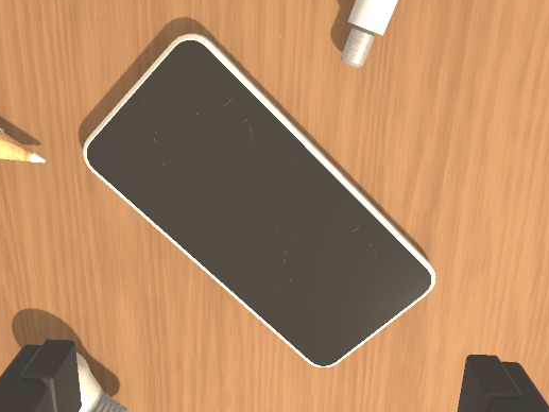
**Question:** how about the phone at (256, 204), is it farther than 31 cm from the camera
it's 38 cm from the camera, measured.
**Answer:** Yes

